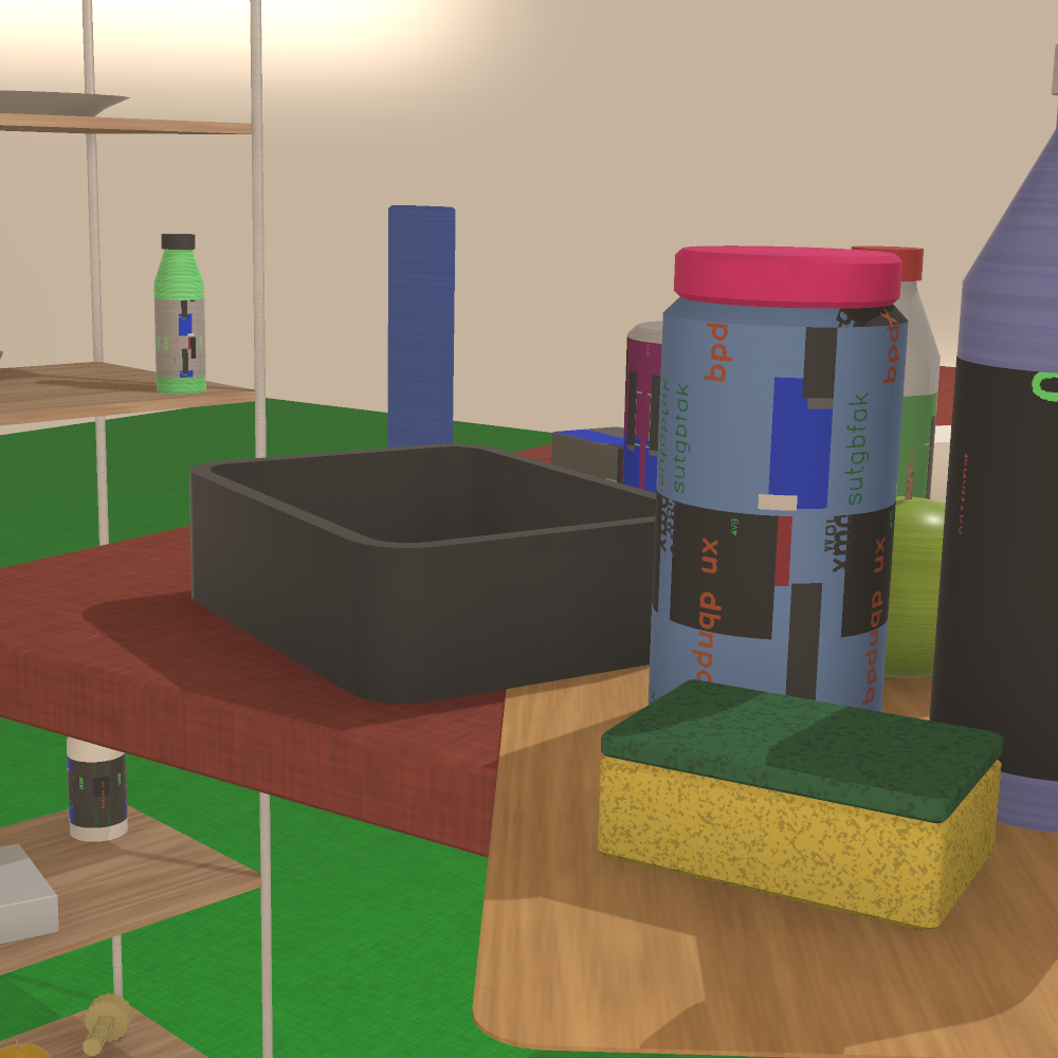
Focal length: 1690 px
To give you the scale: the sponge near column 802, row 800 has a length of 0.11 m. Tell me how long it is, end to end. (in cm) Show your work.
Actual size = 11.0 cm (given)
No estimate is needed, so the answer is 11.0 cm.
